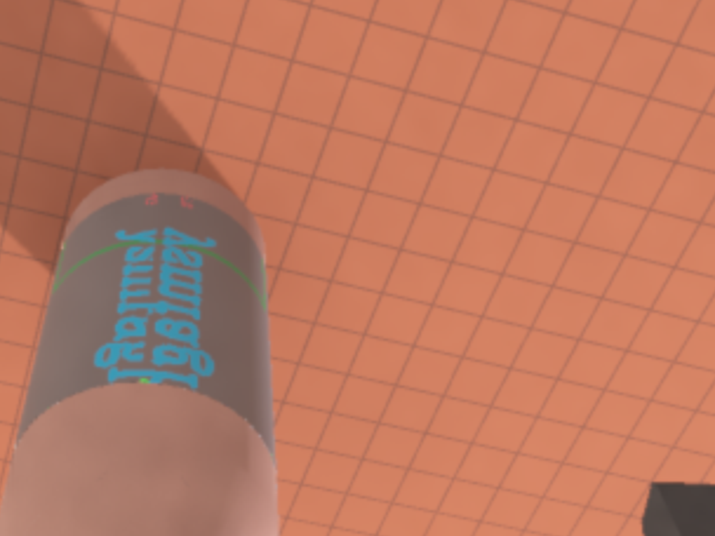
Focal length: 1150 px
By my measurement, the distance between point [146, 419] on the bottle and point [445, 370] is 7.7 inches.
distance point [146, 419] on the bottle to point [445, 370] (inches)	7.7
